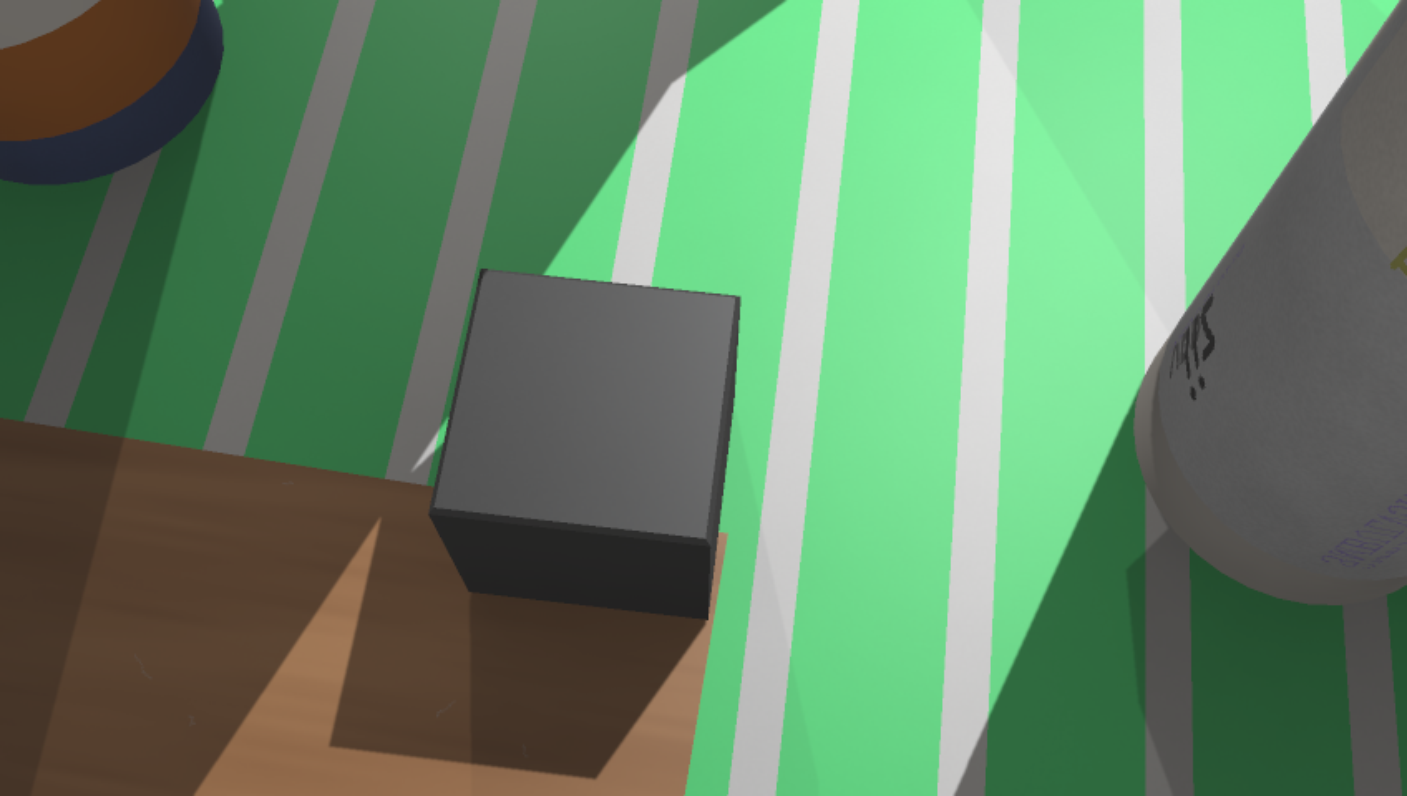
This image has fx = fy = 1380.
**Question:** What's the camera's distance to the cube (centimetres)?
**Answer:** 20.4

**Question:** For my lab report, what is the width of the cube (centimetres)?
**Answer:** 4.2

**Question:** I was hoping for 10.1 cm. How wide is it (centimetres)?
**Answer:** 4.2

